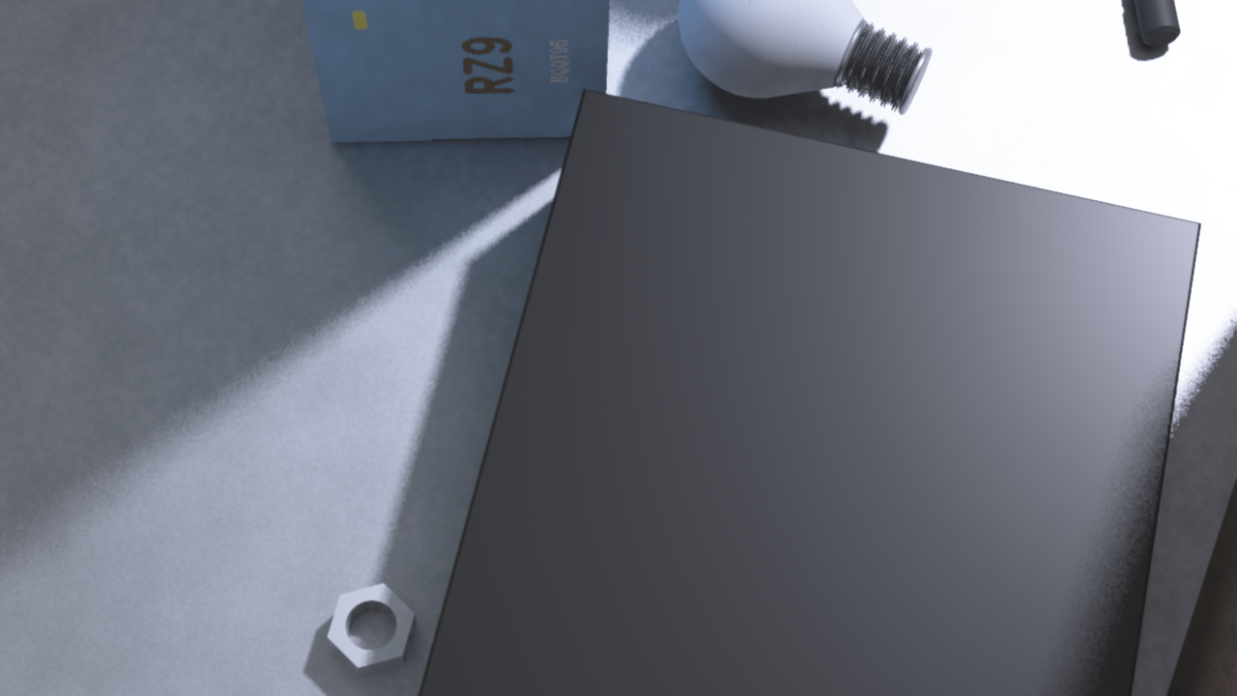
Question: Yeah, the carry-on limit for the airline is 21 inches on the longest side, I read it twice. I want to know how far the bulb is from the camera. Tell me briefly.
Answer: The bulb sits about 19.6 inches away.

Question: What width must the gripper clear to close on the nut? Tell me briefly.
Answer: The nut: about 0.7 inches.

